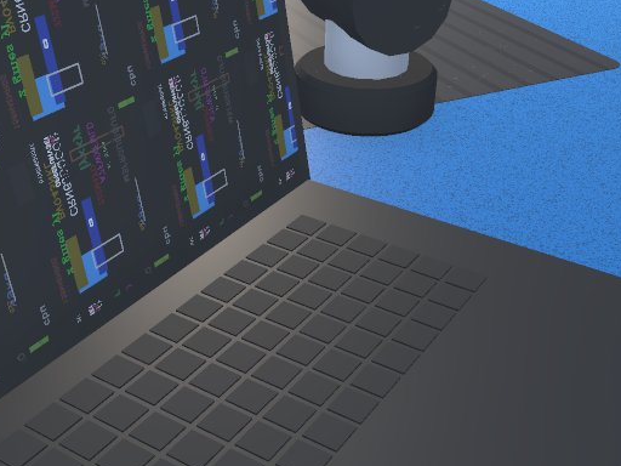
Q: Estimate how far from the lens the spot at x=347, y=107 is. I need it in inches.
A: 24.8 in.
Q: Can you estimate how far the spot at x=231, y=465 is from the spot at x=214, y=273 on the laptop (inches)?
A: 5.3 in.
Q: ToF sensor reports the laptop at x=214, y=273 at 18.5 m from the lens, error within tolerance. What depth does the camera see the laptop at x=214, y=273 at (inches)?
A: That 18.5 m doesn't fit this picture. I'd estimate 18.5 in.
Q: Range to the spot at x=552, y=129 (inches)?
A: 26.1 in.
